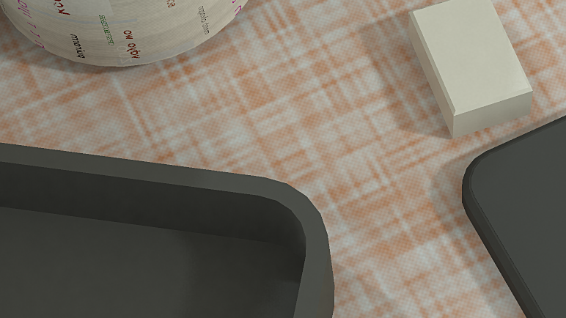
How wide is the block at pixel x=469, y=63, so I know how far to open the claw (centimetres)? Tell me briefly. About 2.1 centimeters.
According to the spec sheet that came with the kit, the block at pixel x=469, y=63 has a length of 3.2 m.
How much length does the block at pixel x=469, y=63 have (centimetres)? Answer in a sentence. I think there's been a mix-up: it looks like 3.2 centimeters, not 3.2 m.
